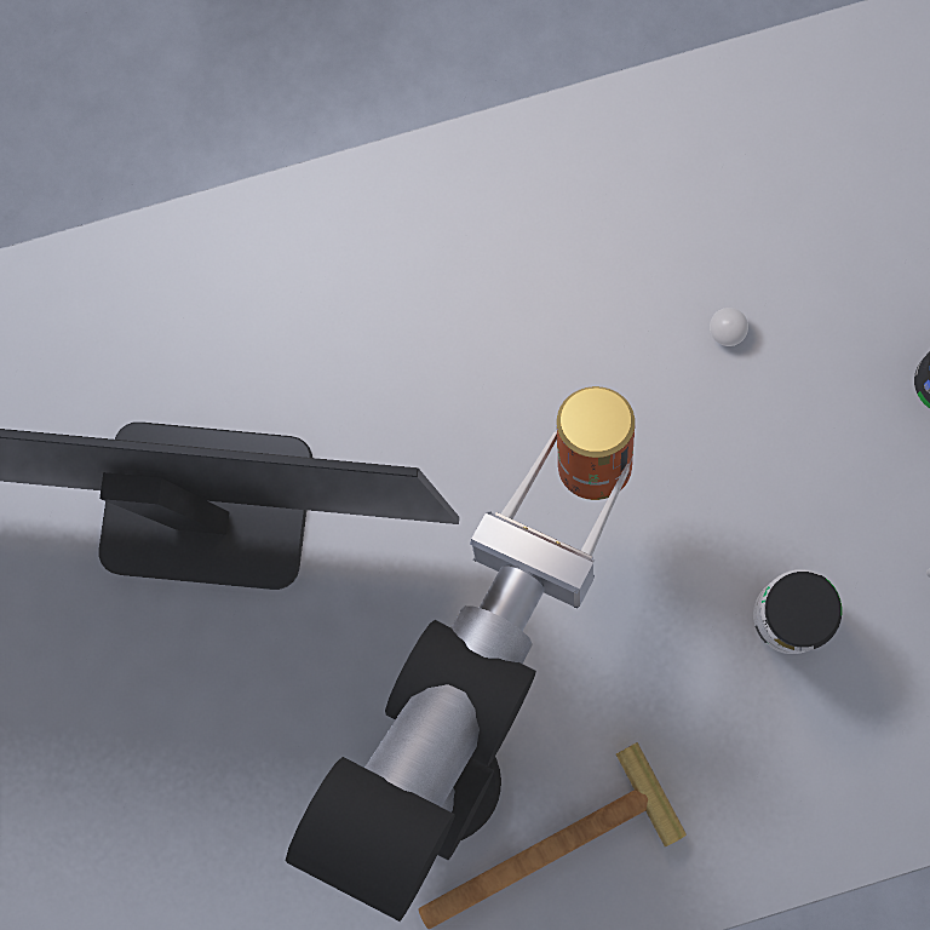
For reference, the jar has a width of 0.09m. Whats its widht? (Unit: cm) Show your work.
True span: about 9.0 cm (given)
Answer: 9.0 cm
